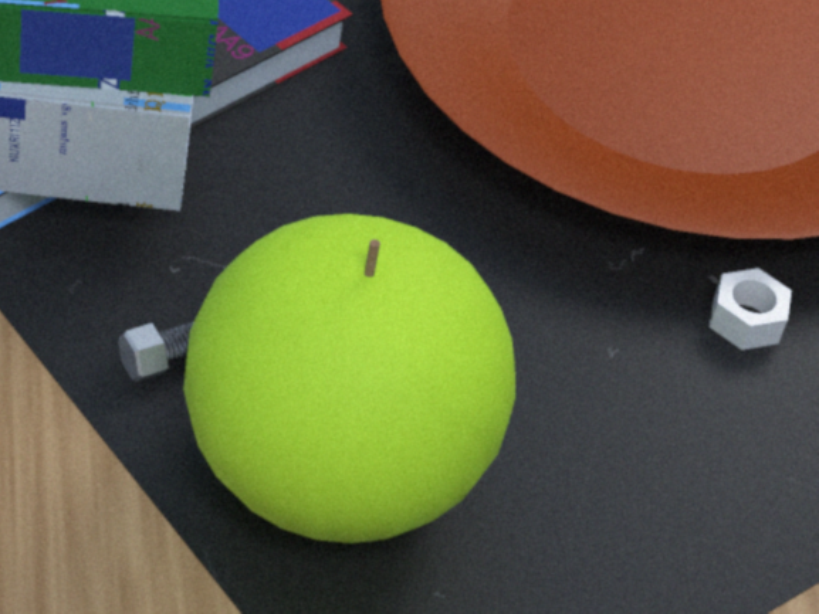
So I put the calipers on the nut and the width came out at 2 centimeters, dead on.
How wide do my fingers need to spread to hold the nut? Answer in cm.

2 centimeters.

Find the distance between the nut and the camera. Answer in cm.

66.7 centimeters.

